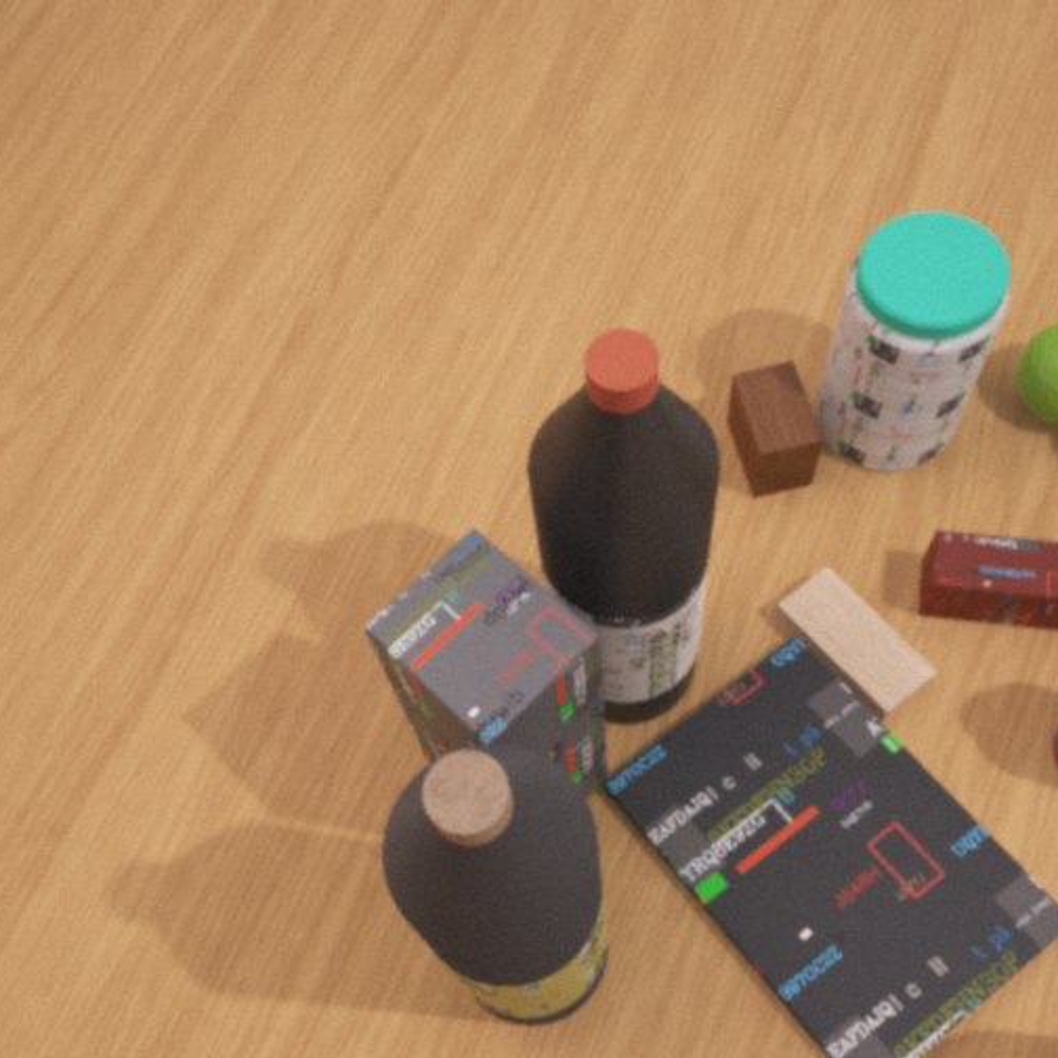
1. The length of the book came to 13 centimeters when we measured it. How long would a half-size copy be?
It works out to 6.5 centimeters.
